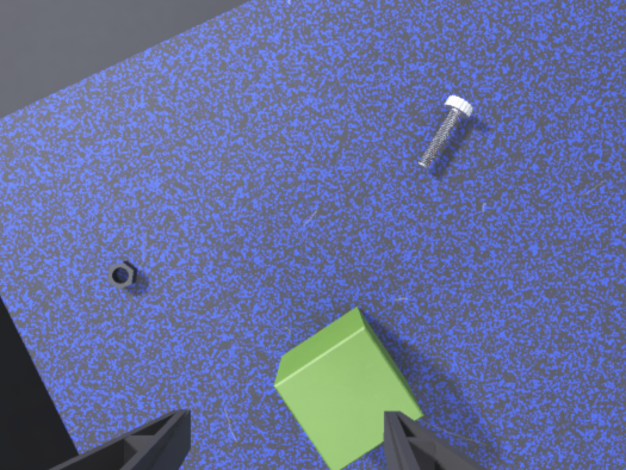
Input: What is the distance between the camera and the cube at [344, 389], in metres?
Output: about 0.23 m
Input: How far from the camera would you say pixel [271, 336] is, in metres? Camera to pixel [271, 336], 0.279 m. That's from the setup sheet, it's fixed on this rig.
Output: 0.279 m
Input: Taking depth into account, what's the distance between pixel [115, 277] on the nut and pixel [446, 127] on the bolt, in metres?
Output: about 0.193 m
